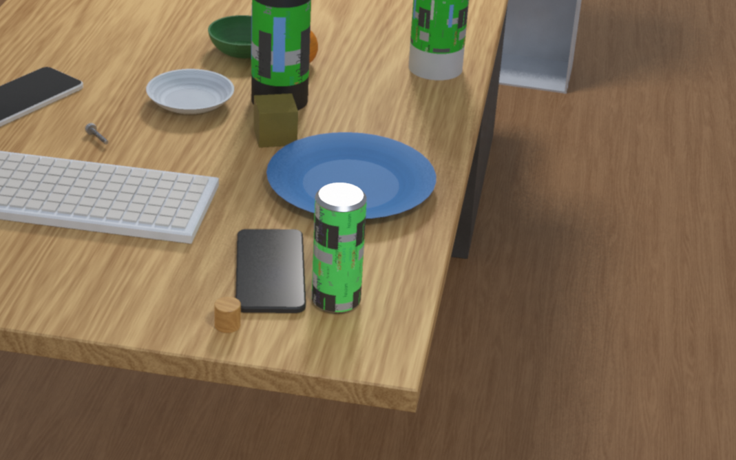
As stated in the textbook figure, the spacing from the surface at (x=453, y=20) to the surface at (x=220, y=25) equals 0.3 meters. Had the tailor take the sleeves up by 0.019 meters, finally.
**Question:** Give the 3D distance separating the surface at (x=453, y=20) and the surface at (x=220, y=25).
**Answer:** 0.3 meters

